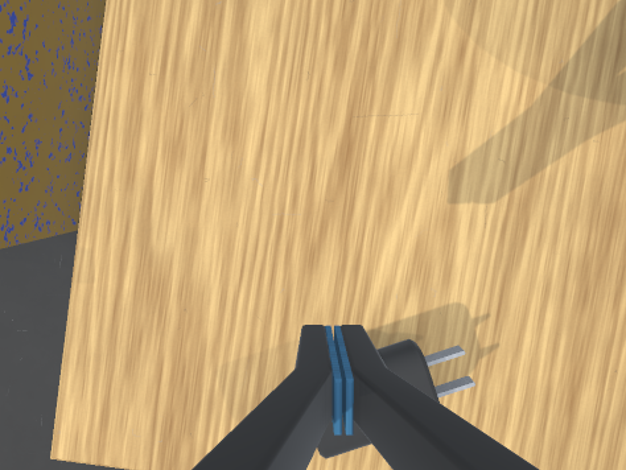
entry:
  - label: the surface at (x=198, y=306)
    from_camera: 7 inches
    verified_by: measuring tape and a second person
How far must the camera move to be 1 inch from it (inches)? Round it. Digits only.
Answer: 6
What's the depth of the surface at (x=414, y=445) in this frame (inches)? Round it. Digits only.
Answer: 3
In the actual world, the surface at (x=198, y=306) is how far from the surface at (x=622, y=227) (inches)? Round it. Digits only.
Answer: 6
